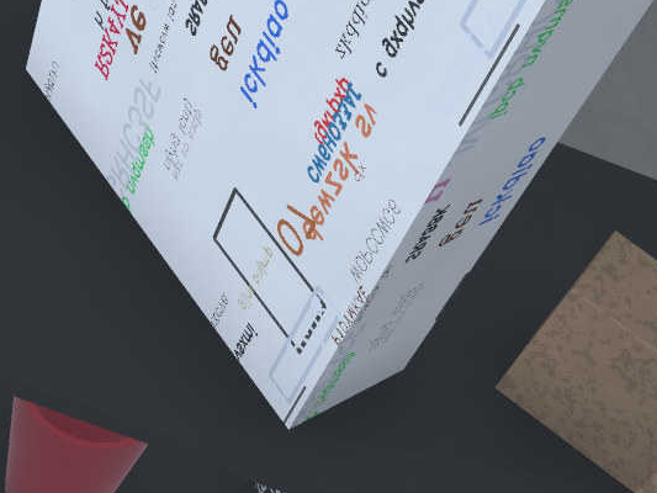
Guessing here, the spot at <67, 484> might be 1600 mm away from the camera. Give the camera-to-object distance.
~717 mm
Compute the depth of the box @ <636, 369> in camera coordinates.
~556 mm
